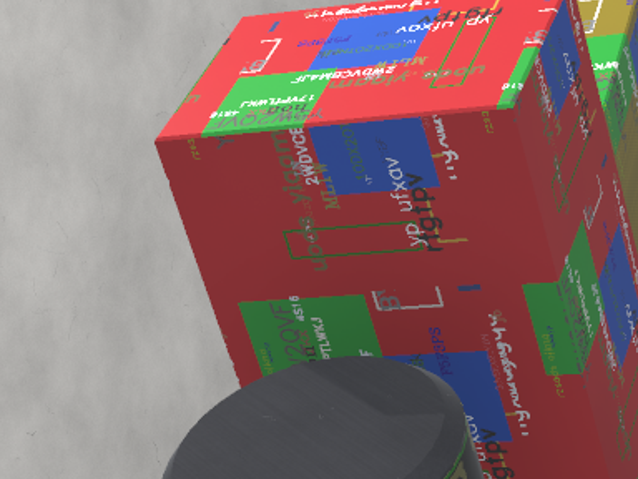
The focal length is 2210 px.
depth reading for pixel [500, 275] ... 545 mm
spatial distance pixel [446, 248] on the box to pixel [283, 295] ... 49 mm
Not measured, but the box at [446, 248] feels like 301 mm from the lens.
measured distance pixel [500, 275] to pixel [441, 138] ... 40 mm
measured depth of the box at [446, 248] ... 546 mm
